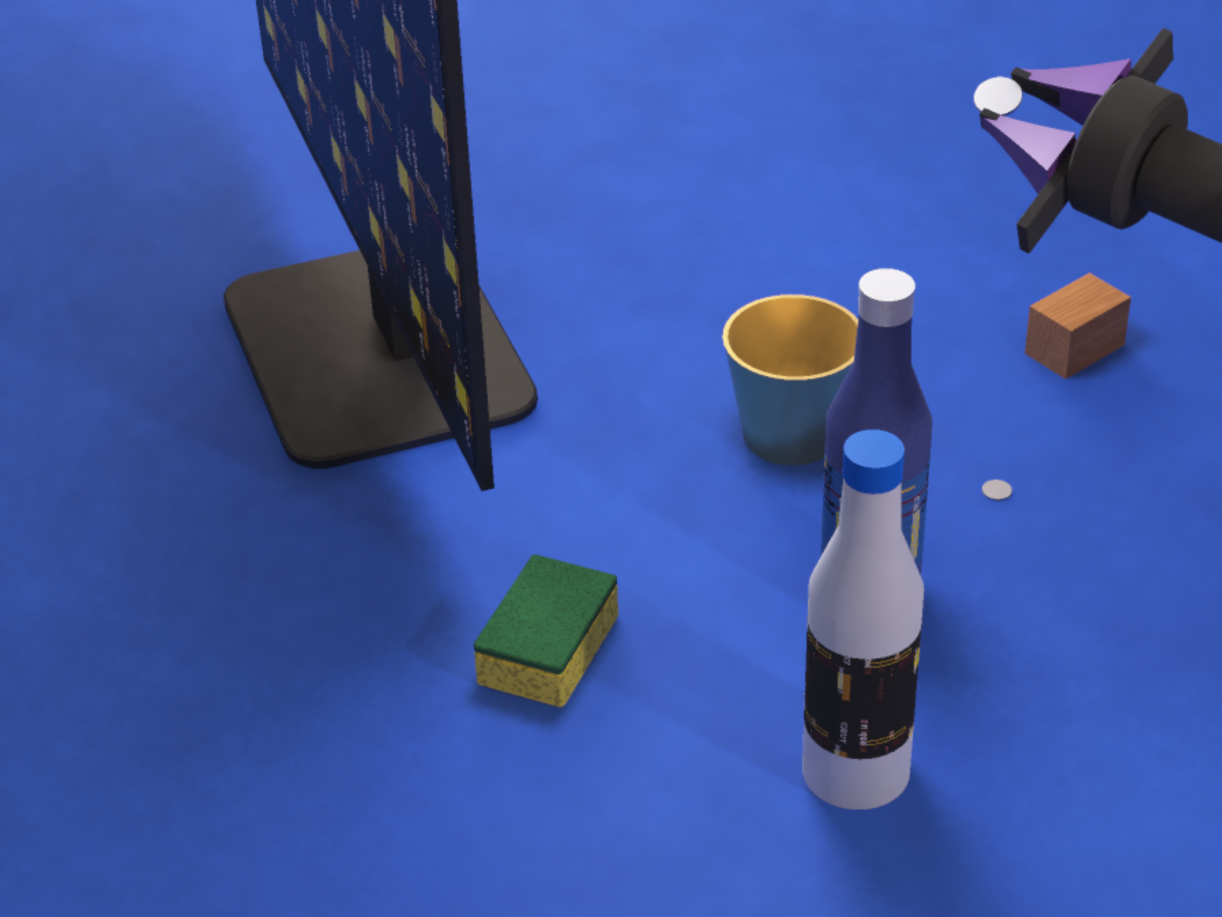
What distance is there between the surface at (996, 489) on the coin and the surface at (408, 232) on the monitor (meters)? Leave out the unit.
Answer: 0.4
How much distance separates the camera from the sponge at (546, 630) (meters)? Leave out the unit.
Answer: 1.4
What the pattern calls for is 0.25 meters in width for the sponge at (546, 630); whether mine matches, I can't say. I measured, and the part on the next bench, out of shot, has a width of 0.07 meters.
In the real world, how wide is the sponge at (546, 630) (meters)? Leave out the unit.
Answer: 0.06
